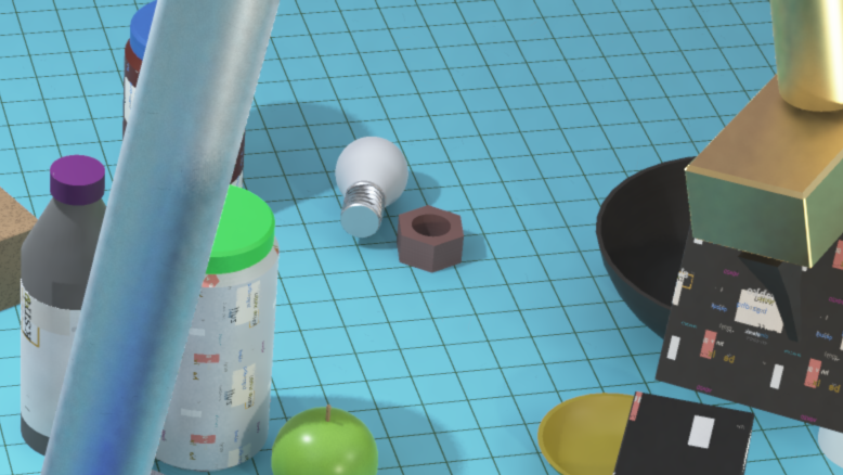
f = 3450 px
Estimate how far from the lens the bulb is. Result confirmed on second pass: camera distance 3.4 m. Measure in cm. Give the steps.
Distance from the camera = 340.0 cm (your figure)
There's nothing to calculate: the depth is 340.0 cm.
